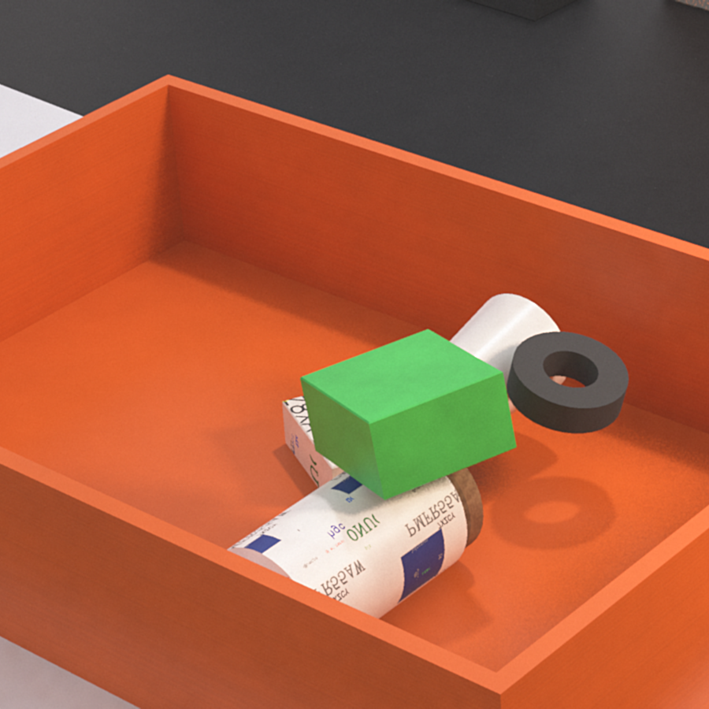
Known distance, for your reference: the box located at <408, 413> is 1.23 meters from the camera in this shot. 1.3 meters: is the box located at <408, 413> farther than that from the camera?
No.
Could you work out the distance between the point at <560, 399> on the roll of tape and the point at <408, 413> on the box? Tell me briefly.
0.11 meters
